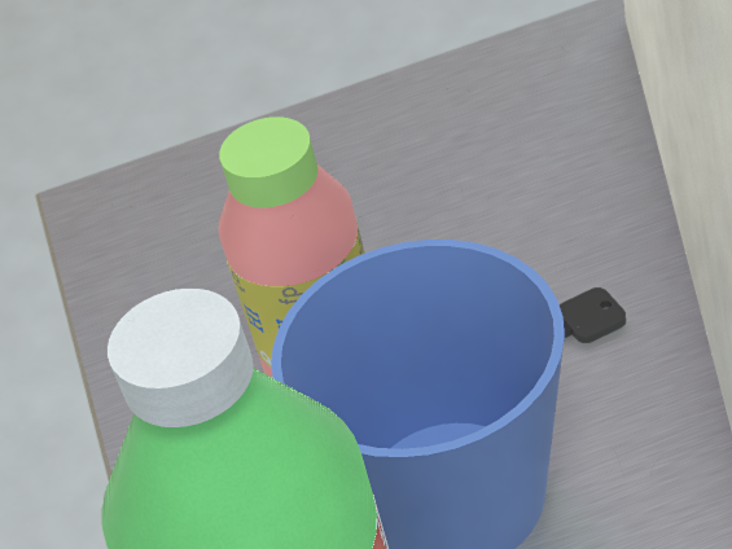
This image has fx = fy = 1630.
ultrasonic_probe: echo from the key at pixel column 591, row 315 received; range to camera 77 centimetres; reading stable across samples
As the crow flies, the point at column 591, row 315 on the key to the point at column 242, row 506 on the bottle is 32 centimetres.
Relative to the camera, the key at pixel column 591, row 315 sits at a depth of 77 centimetres.
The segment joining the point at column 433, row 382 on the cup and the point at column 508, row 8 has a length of 220 centimetres.
